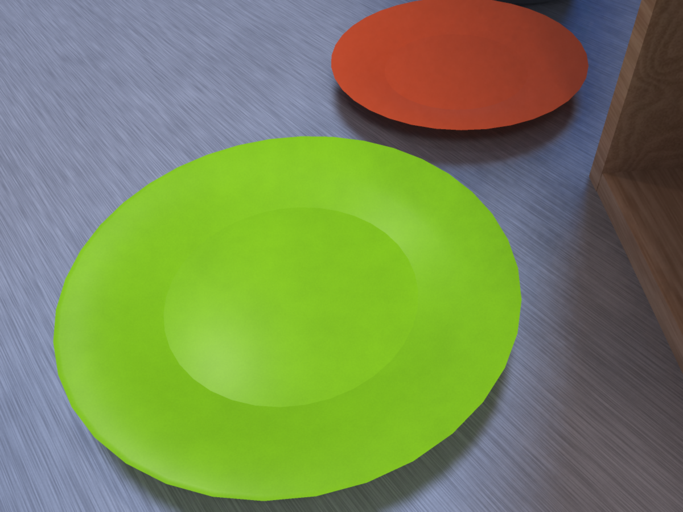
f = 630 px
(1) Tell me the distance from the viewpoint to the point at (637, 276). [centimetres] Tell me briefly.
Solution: The depth of the point at (637, 276) is 36 centimeters.
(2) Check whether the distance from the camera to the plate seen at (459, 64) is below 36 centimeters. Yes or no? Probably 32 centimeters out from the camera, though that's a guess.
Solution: no
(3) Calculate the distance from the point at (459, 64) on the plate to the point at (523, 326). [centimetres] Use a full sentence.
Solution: As the crow flies, the point at (459, 64) on the plate to the point at (523, 326) is 27 centimeters.
